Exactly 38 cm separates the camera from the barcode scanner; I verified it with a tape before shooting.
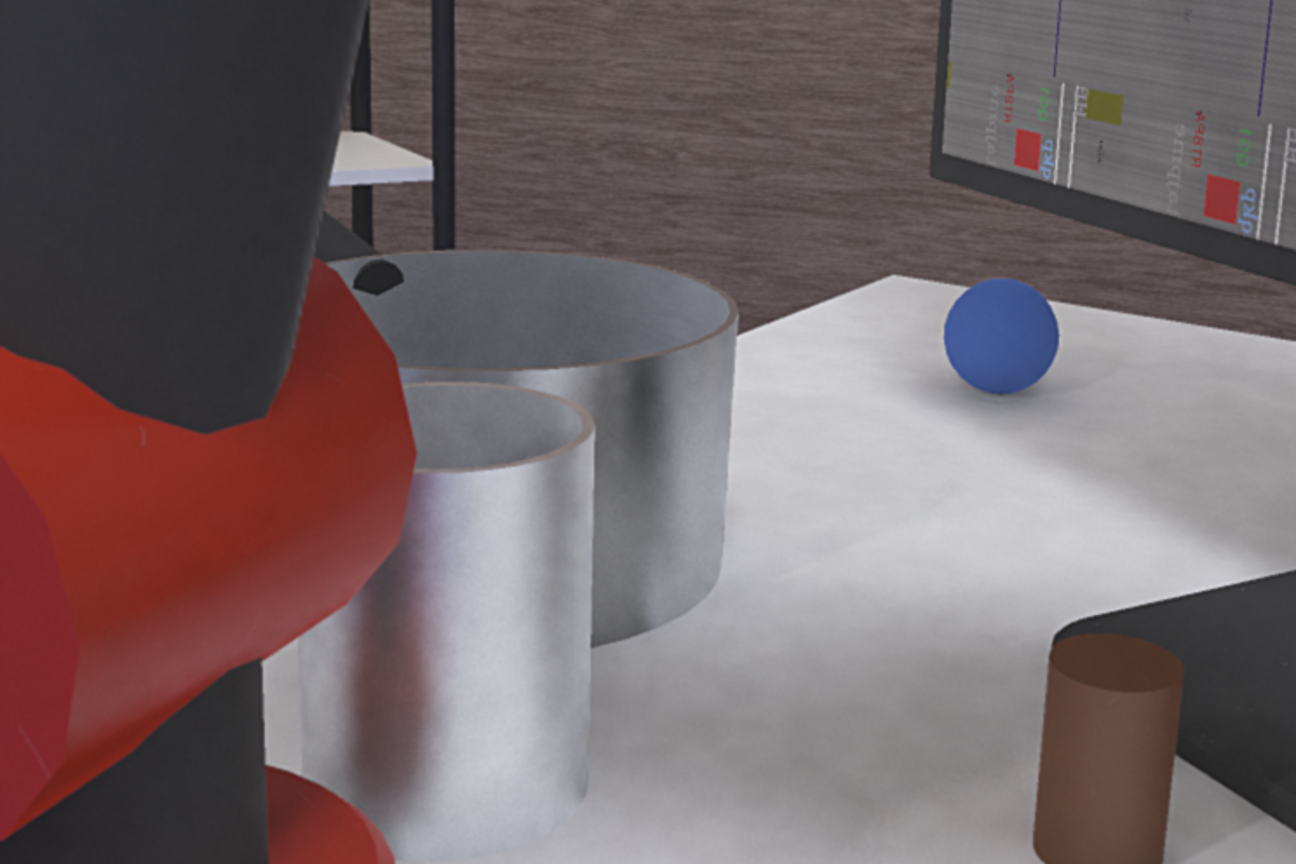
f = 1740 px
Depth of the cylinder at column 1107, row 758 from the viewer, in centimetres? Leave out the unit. 43.1
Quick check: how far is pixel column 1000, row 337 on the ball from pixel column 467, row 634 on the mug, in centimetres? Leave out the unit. 44.5
